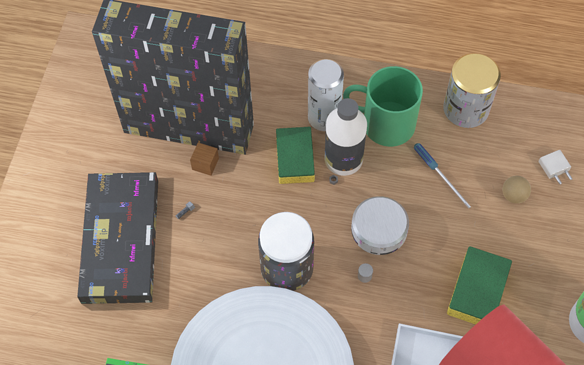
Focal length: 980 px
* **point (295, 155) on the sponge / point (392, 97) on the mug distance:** 0.19 metres
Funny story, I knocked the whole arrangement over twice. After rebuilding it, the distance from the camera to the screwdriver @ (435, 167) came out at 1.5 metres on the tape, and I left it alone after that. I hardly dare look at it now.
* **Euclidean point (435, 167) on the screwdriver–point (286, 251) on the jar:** 0.31 metres
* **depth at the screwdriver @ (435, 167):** 1.5 metres
